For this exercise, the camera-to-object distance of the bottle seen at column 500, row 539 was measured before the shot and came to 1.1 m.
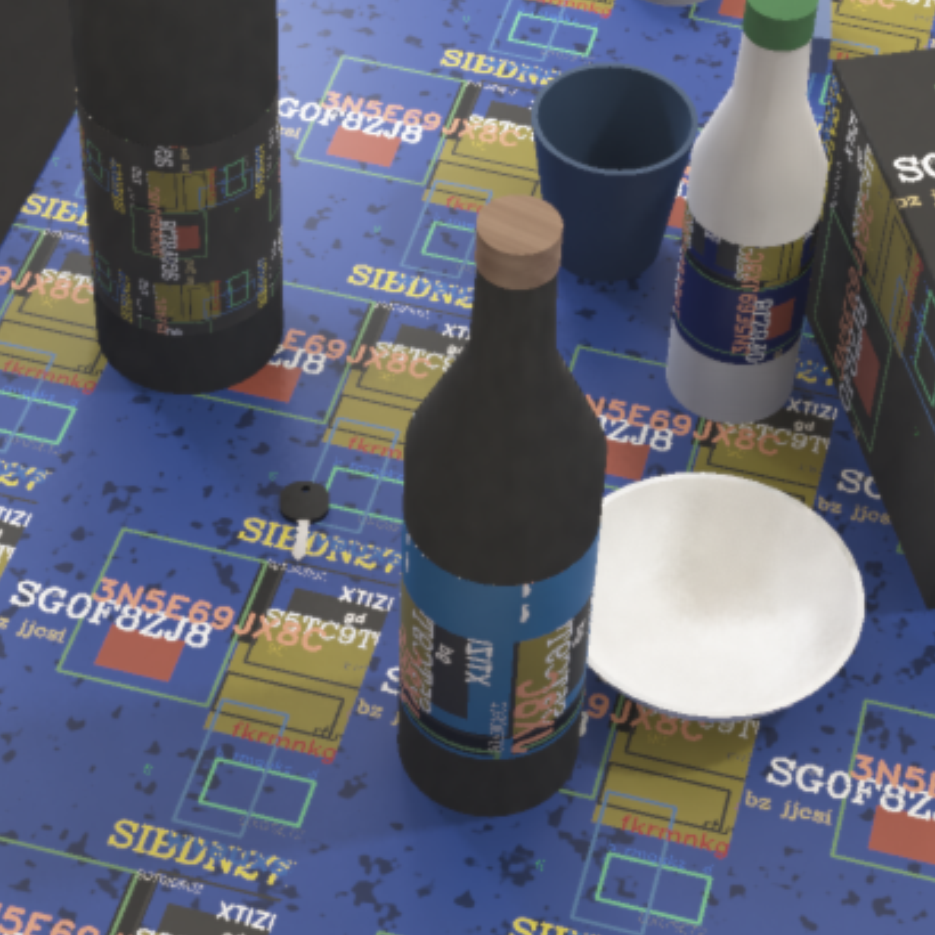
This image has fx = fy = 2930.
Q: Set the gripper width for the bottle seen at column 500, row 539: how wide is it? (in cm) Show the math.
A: Distance from the camera = 110.0 cm (as stated)
Edge pixels: (405, 502), (601, 508)
Size in pixels = √((601 − 405)² + (508 − 502)²) = 196 px
Actual size = distance from the camera × size in pixels / focal length = 110.0 × 196 / 2930 = 7.4 cm
